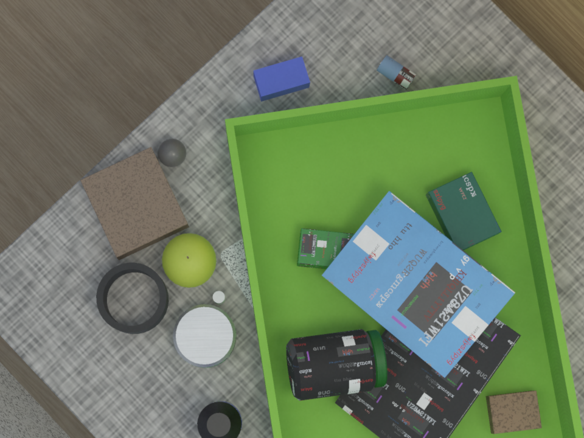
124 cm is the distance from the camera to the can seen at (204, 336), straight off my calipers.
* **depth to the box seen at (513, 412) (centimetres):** 124
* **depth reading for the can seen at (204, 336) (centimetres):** 124
